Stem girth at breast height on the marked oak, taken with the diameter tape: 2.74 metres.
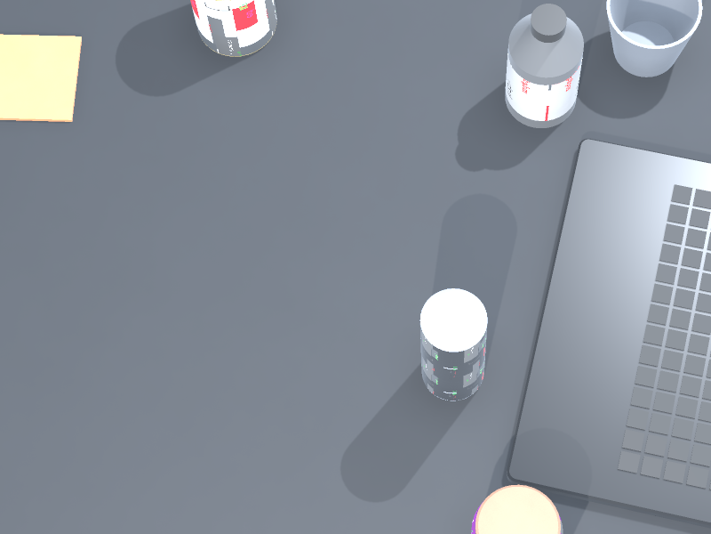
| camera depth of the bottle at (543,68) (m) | 1.6 |
